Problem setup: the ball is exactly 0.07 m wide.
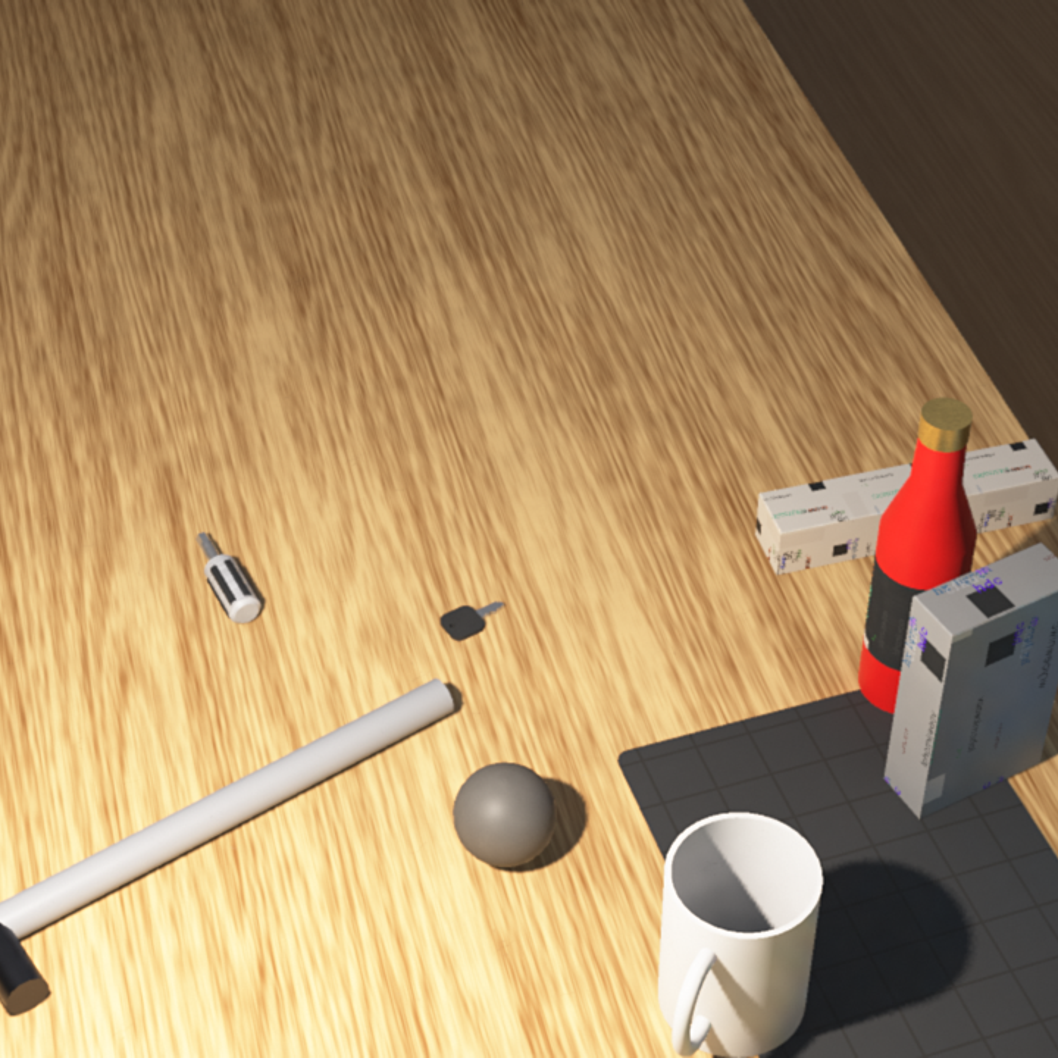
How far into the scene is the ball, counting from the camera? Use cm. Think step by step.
True span = 7.0 cm (your figure)
Endpoints: (453, 814), (556, 814)
Span in the image = 556 - 453 = 103 px
Focal length ≈ 2200 px
Distance = focal length × true span / span in the image = 2200 × 7.0 / 103 = 149.5 cm
